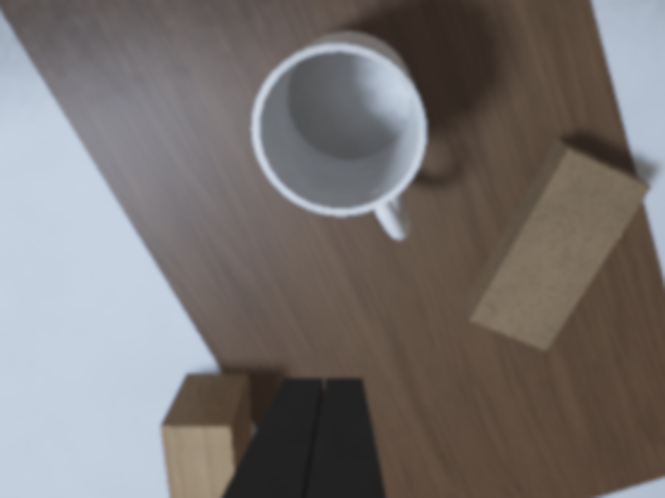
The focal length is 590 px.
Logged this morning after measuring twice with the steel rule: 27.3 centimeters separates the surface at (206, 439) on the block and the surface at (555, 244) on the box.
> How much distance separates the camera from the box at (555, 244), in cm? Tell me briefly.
The box at (555, 244) sits 37.7 centimeters from the camera.
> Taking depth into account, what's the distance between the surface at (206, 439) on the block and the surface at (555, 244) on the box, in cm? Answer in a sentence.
Taking depth into account, the surface at (206, 439) on the block and the surface at (555, 244) on the box are 27.3 centimeters apart.
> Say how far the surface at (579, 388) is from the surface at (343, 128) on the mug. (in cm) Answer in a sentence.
The surface at (343, 128) on the mug and the surface at (579, 388) are 27.9 centimeters apart.
